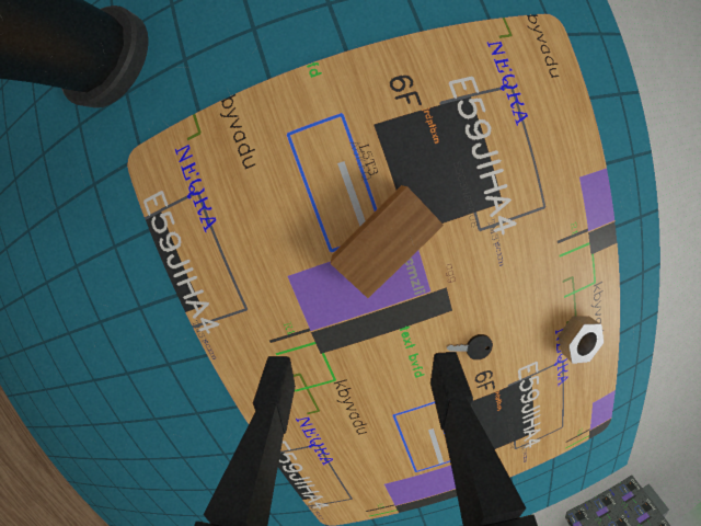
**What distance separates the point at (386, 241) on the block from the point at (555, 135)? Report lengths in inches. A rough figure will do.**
7 inches

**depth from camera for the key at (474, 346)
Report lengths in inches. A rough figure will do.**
10 inches

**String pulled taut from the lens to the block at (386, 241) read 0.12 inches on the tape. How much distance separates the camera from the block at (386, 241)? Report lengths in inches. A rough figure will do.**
About 9 inches, going by the photo. Is 0.12 inches a typo?

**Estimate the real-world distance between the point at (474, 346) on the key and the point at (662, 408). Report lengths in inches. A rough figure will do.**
81 inches

